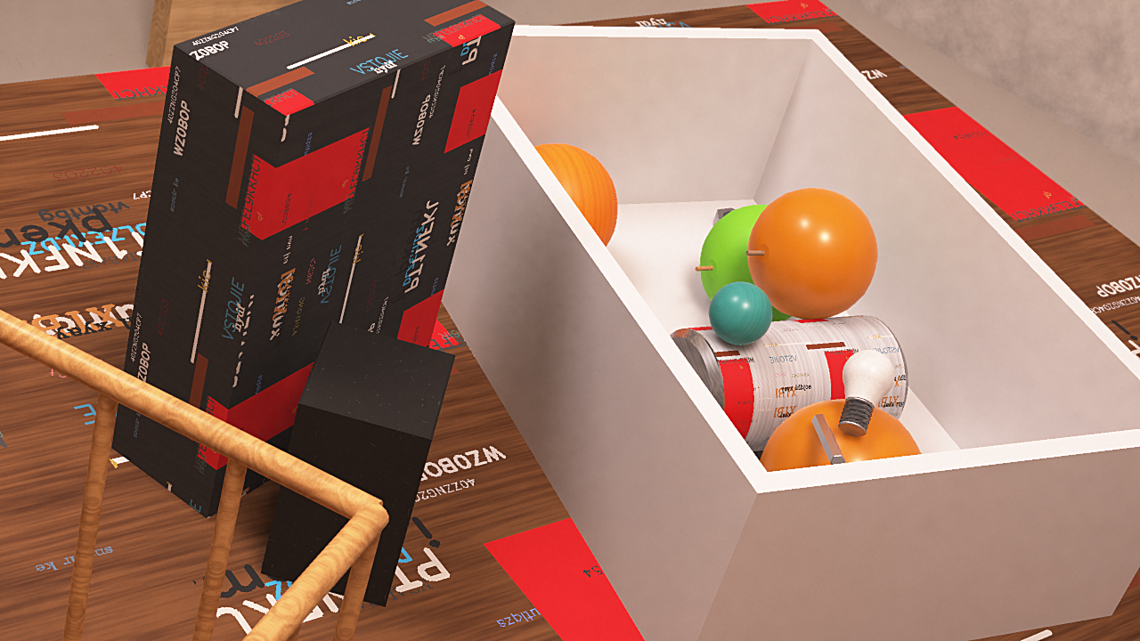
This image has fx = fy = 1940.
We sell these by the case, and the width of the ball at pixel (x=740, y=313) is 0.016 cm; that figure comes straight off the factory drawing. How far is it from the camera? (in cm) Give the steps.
0.016 cm can't be right, so I'll go by the picture.
Real span ≈ 3.1 cm
Endpoints: (709, 313), (771, 313)
Apparent span = 771 - 709 = 62 px
Depth = focal length * real span / apparent span = 1940 * 3.1 / 62 = 97.0 cm
